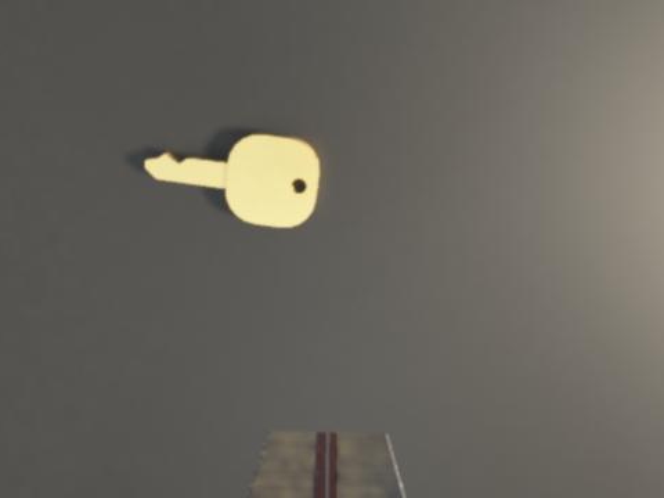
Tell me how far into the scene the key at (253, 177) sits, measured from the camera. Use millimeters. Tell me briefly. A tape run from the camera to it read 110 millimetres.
The key at (253, 177) is at a depth of 110 millimetres.
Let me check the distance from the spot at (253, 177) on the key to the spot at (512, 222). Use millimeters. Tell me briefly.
The spot at (253, 177) on the key and the spot at (512, 222) are 53 millimetres apart.
